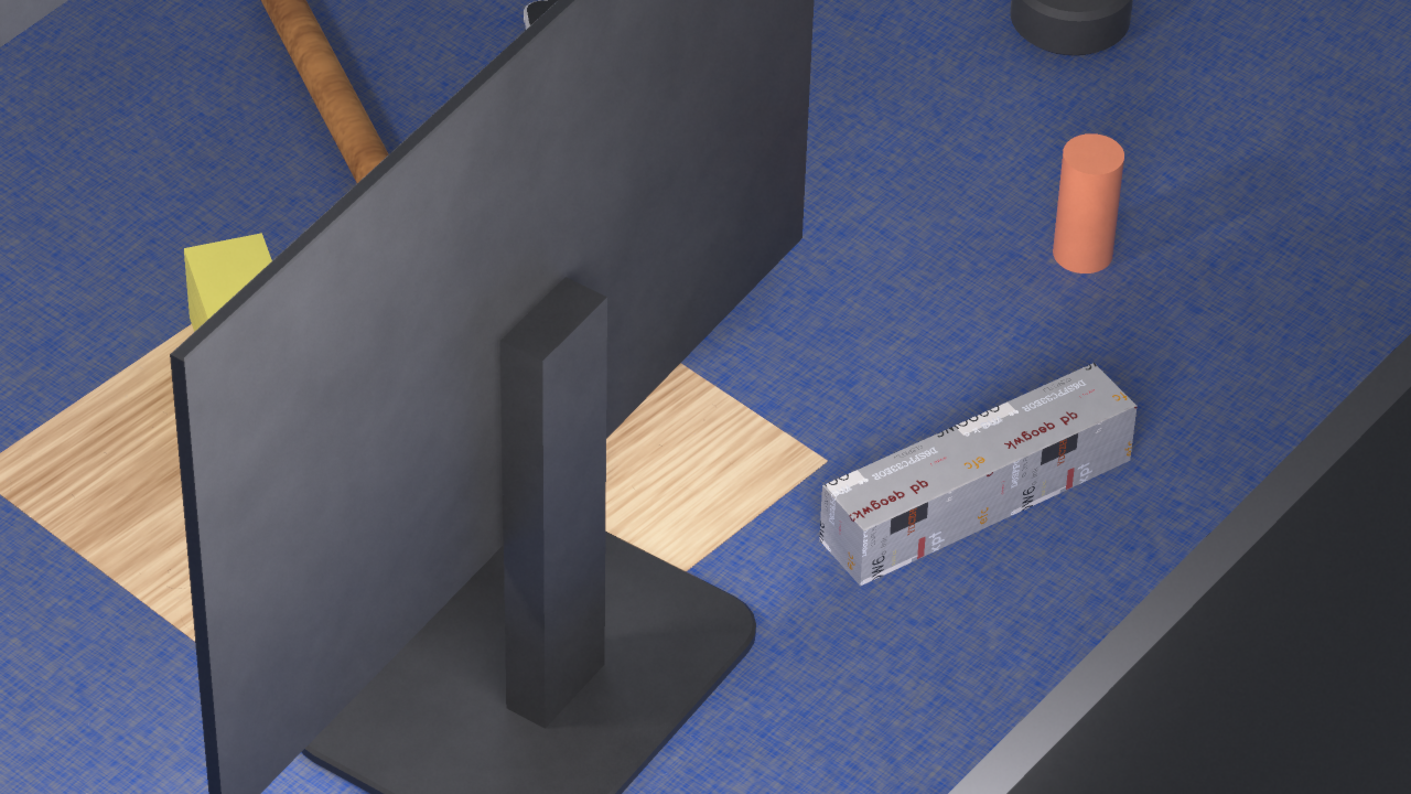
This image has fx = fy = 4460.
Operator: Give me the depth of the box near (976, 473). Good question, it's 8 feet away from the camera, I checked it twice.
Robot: 8 feet
